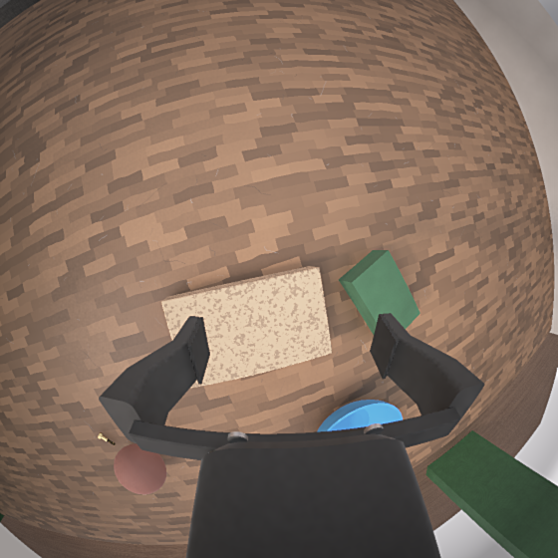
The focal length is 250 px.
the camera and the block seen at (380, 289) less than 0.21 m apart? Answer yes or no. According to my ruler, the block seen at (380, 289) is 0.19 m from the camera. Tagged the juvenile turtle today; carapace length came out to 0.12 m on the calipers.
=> Yes
